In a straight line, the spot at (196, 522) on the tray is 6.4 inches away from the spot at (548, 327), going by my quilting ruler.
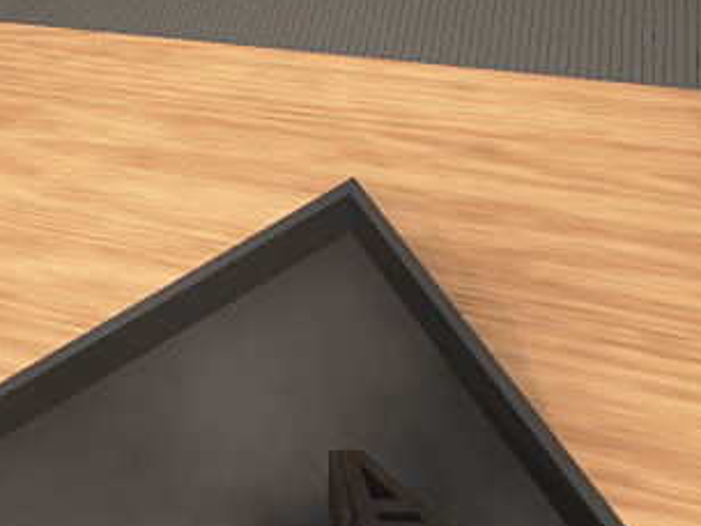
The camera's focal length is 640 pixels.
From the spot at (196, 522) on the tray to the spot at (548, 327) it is 6.4 inches.
